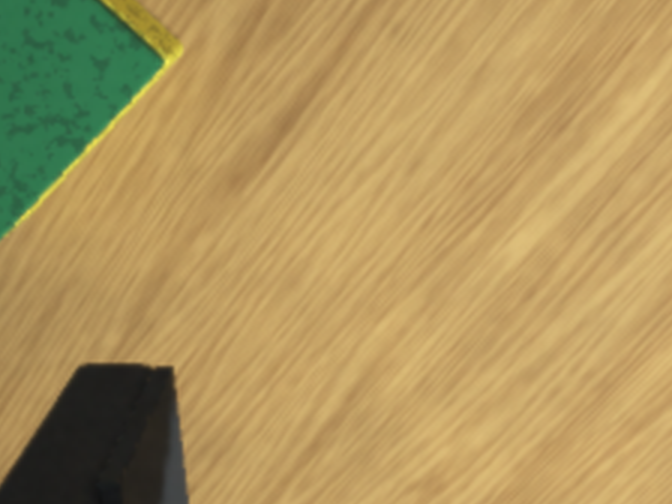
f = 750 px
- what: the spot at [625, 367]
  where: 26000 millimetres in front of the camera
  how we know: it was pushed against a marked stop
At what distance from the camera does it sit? I think there's been a mix-up: it looks like 291 millimetres, not 26000 millimetres.
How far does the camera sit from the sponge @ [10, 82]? 232 millimetres.
